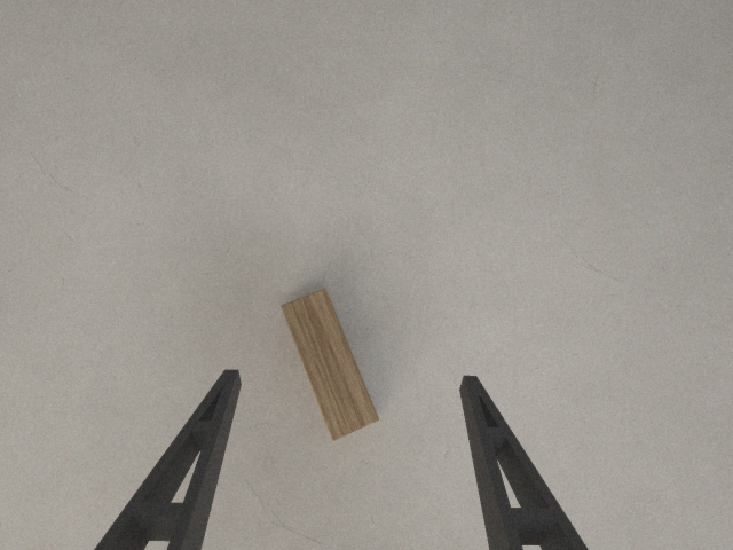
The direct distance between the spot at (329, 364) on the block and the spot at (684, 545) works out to 28.1 centimeters.
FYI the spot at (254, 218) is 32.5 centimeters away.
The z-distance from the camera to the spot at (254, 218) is 32.5 centimeters.
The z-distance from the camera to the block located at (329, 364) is 28.5 centimeters.
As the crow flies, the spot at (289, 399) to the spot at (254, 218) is 13.4 centimeters.
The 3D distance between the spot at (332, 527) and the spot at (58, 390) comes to 20.1 centimeters.
